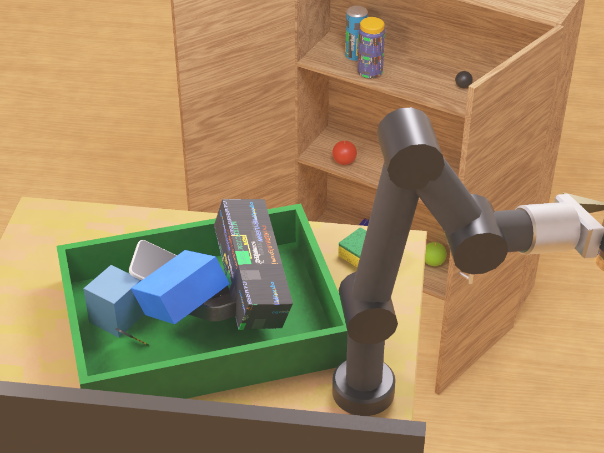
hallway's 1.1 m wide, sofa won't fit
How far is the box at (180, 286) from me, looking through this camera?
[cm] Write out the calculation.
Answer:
True size ≈ 13.8 cm
Endpoints: (144, 312), (217, 260)
Size in pixels = √((217 - 144)² + (312 - 260)²) = 90 px
Focal length ≈ 1170 px
Distance from the camera = focal length × true size / size in pixels = 1170 × 13.8 / 90 = 179.4 cm
